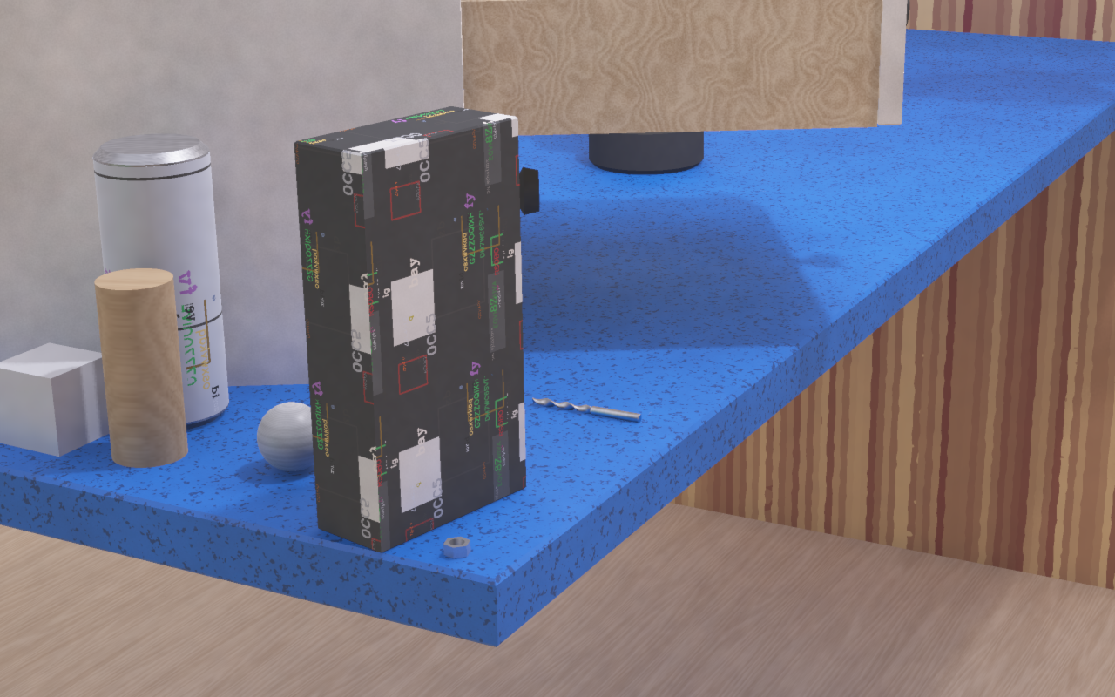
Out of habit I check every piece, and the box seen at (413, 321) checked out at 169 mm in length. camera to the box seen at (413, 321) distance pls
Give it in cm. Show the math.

True size ~ 16.9 cm (given)
Edges: (405, 117), (430, 530)
Size in pixels = sqrt((430 - 405)**2 + (530 - 117)**2) = 414 px
Focal length ~ 1850 px
Depth = focal length * true size / size in pixels = 1850 * 16.9 / 414 = 75.5 cm
